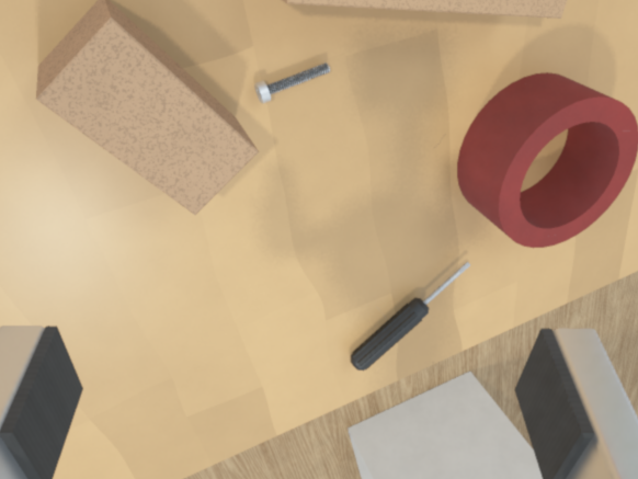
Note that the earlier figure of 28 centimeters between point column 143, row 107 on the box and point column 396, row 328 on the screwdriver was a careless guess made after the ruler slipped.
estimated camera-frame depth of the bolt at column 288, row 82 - 31 centimeters
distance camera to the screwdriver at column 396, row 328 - 44 centimeters
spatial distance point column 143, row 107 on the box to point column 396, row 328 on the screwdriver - 27 centimeters
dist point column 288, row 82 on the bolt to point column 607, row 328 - 177 centimeters
